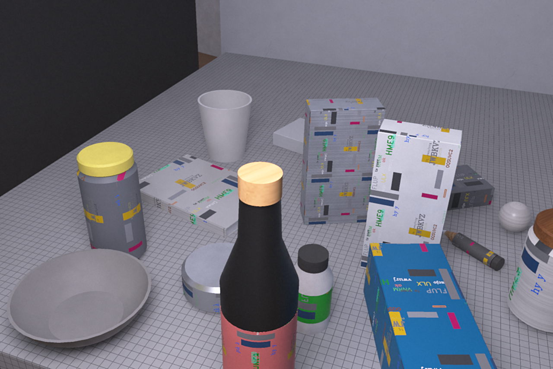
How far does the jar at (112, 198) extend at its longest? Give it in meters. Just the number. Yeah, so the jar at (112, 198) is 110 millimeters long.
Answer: 0.11
